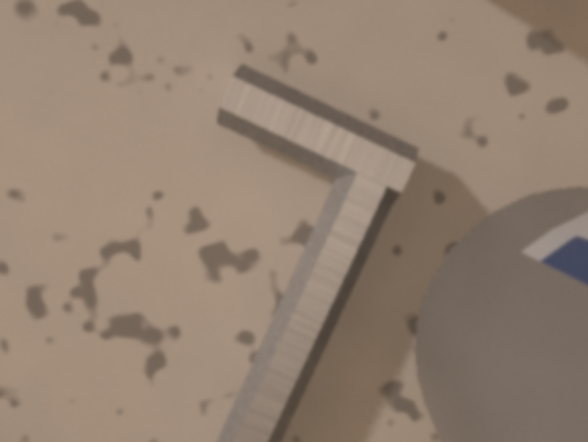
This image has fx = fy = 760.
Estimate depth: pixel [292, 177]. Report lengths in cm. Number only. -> 12.8
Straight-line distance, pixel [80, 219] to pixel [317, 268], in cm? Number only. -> 4.1
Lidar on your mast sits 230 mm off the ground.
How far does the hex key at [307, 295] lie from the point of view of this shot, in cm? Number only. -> 12
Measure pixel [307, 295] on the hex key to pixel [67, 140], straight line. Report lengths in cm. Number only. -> 4.6
